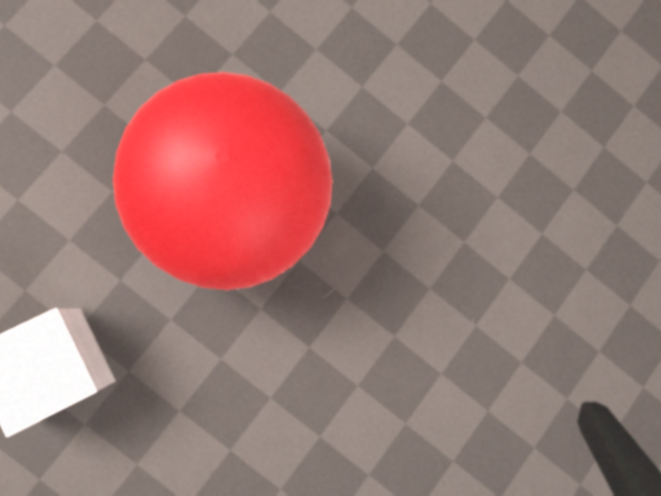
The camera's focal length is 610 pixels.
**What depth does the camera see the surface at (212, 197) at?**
17.8 cm

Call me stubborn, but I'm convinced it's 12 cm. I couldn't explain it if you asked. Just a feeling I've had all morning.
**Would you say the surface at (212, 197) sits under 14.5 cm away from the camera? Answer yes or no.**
no

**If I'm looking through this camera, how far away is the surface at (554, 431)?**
26 cm

